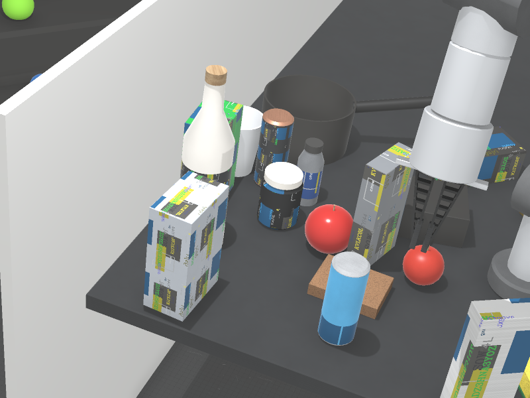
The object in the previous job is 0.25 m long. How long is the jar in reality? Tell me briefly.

Around 0.11 m, longest side.

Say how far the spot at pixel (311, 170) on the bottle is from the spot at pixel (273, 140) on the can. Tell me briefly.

I get 0.08 m.

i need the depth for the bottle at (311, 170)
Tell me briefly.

About 1.58 m.

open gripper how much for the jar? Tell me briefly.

Roughly 0.07 m.

